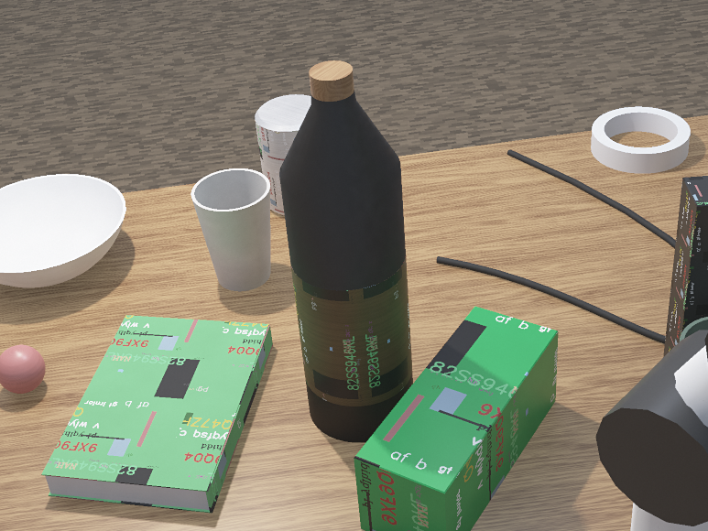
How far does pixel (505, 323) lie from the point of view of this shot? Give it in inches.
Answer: 36.5 inches
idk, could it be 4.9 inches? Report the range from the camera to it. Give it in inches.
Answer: 36.5 inches
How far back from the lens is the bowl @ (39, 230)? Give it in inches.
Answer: 47.7 inches
